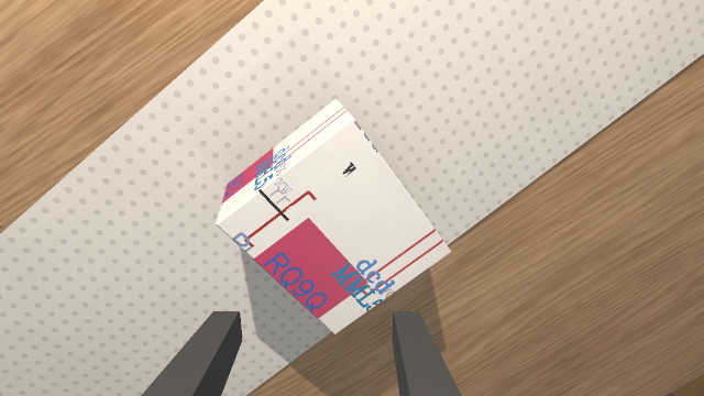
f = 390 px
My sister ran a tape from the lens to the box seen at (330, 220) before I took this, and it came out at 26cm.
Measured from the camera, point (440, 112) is 32.2cm away.
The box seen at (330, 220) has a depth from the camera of 26cm.
